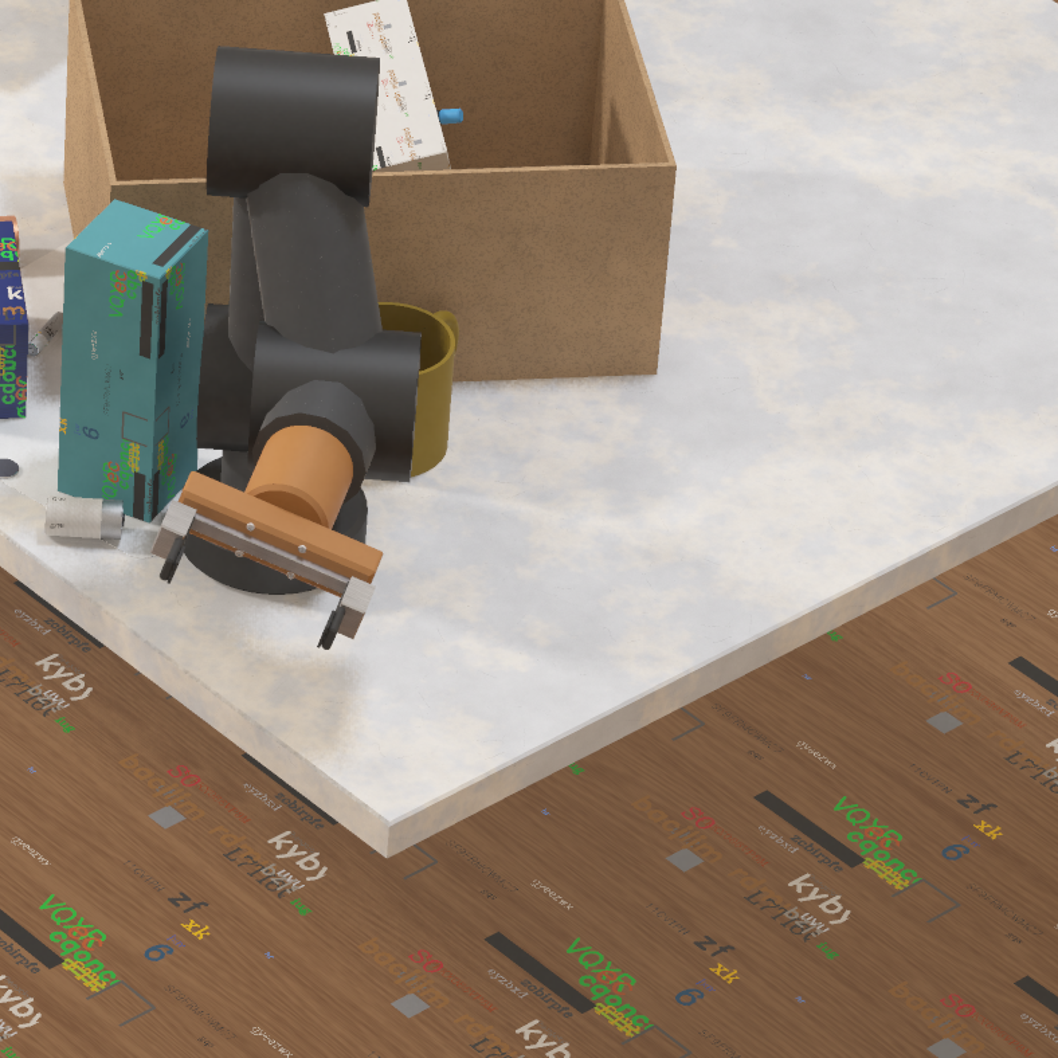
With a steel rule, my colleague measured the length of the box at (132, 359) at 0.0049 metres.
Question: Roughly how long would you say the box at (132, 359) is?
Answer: It looks closer to 0.21 metres, so I'd double-check that 0.0049 metres.

